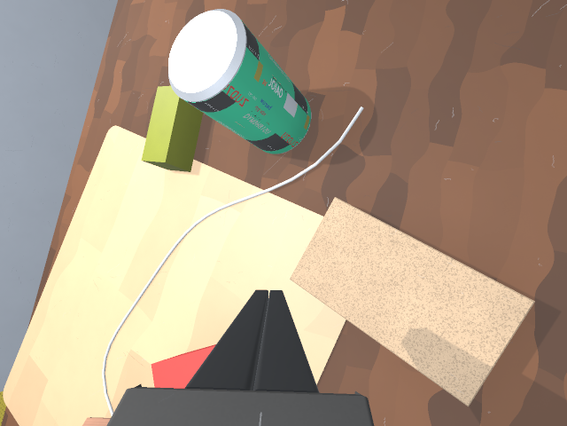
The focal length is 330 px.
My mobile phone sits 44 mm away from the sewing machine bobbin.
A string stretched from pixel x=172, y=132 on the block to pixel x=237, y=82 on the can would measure 150 mm.
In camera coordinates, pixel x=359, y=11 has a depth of 307 mm.
